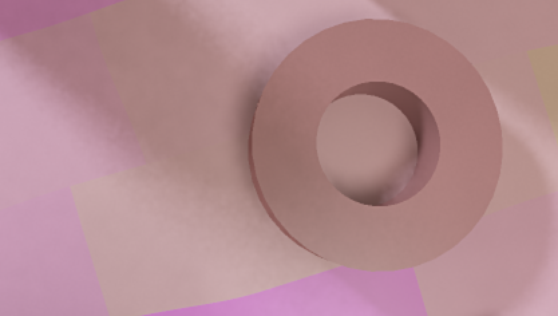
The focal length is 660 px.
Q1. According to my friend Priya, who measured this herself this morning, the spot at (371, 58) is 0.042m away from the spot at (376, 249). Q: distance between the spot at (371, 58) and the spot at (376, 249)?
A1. 0.042m.

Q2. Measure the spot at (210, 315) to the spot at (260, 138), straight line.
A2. 0.045m.

